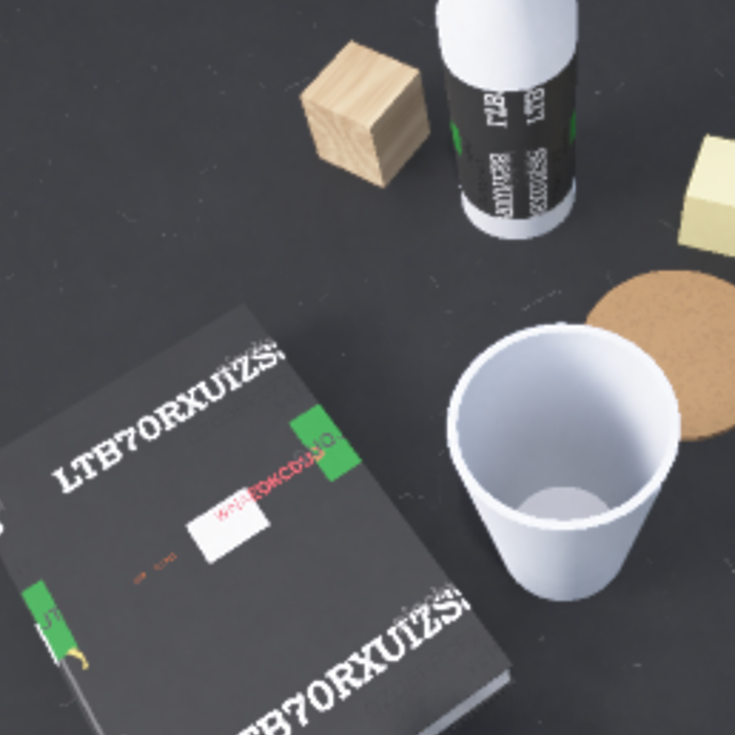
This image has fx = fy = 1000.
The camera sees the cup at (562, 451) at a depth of 40.3 centimeters.
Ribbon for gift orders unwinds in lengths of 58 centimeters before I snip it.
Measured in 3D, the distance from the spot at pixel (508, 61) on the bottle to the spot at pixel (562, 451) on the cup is 15.7 centimeters.
